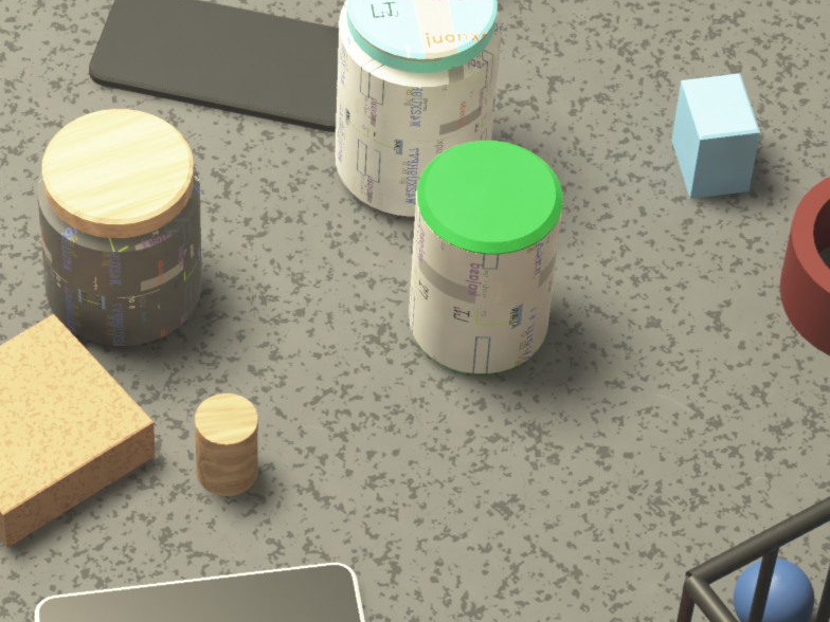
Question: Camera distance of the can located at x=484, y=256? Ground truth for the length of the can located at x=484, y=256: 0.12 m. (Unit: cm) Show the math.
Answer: True size = 12.0 cm (your figure)
Endpoints: (478, 374), (493, 141)
Apparent size = √((493 - 478)² + (374 - 141)²) = 233 px
Focal length ≈ 3260 px
Distance = focal length · true size / apparent size = 3260 · 12.0 / 233 = 167.9 cm
